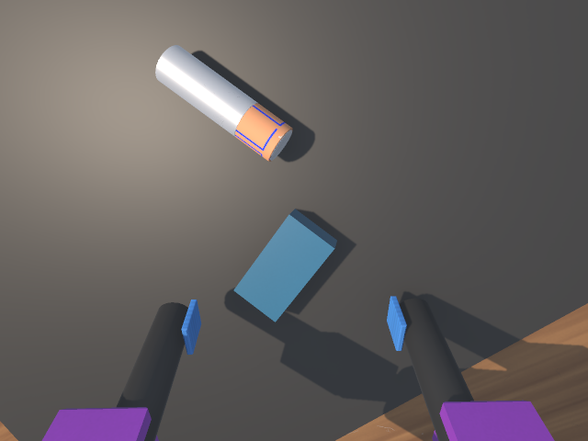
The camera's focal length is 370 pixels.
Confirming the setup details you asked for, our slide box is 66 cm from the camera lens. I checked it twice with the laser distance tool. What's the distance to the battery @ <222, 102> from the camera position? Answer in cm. 12.4 centimetres.
